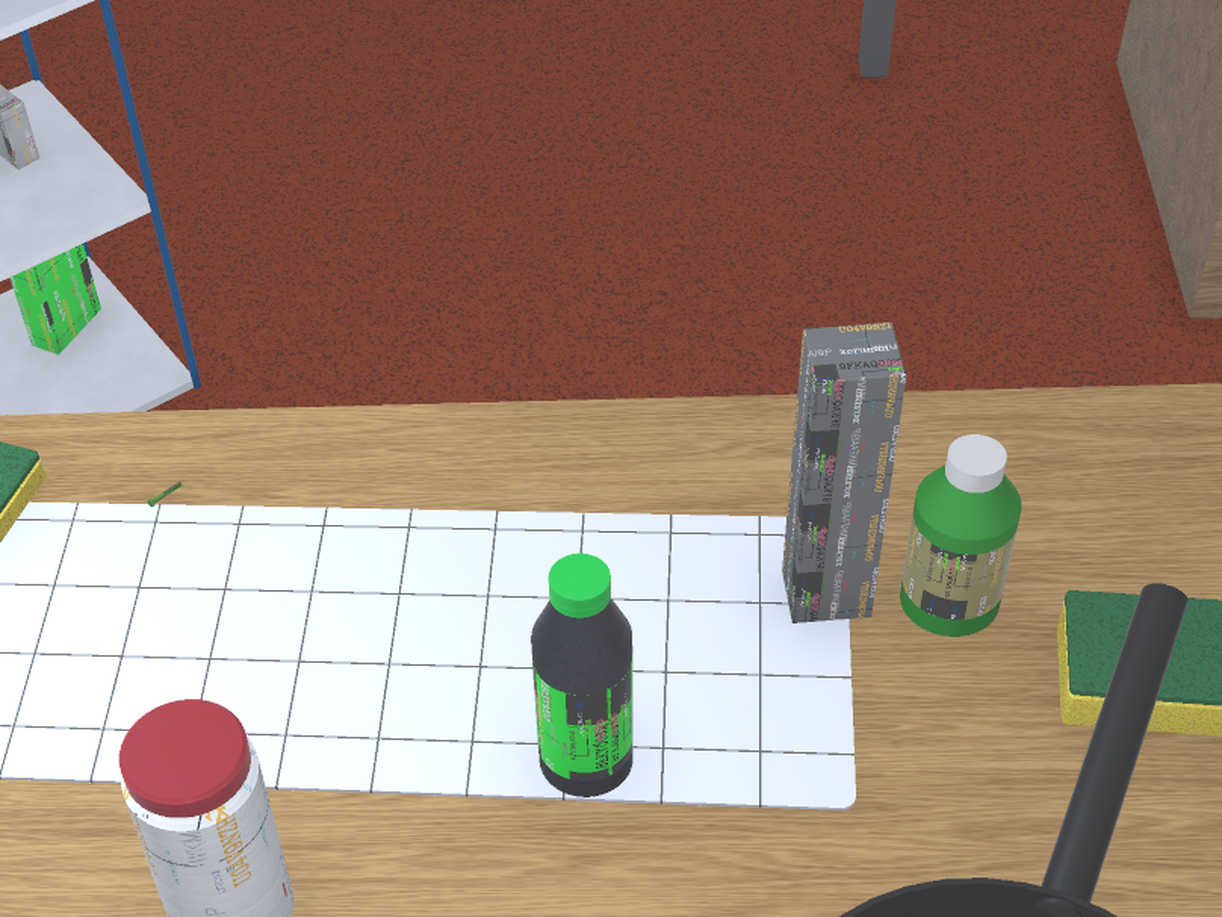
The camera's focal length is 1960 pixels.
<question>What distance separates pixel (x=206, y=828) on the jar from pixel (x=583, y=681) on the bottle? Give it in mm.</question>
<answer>201</answer>
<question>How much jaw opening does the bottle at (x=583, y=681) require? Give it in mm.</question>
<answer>48</answer>
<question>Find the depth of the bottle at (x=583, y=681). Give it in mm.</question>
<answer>968</answer>
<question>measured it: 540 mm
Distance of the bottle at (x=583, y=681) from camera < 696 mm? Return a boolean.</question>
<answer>True</answer>
